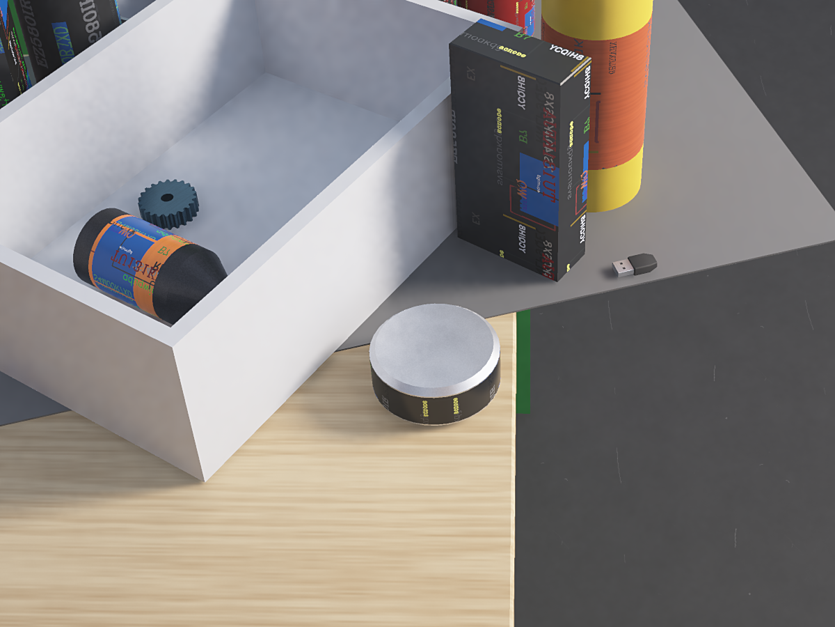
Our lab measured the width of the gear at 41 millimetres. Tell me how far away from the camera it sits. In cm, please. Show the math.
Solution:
True size ≈ 4.1 cm (given)
Edges: (140, 211), (197, 198)
Size in pixels = √((197 − 140)² + (211 − 198)²) = 58 px
Focal length ≈ 1450 px
Depth = focal length × true size / size in pixels = 1450 × 4.1 / 58 = 102.5 cm
